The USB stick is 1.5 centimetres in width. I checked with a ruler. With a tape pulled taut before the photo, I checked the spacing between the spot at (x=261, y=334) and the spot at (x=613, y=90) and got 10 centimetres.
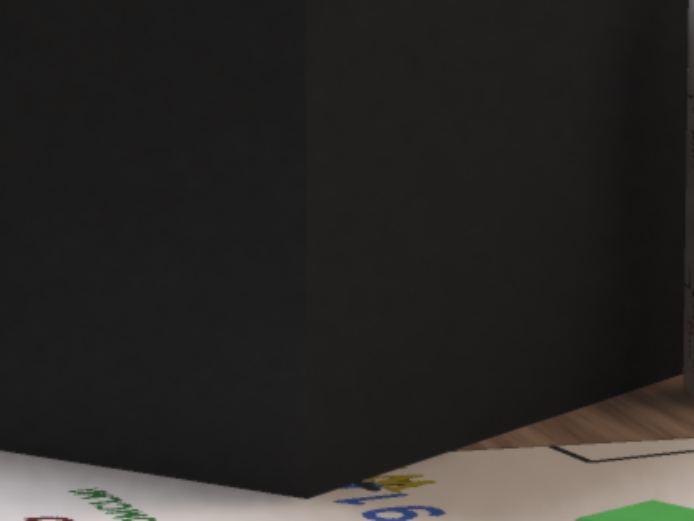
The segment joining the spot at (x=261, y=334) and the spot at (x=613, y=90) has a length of 10 centimetres.
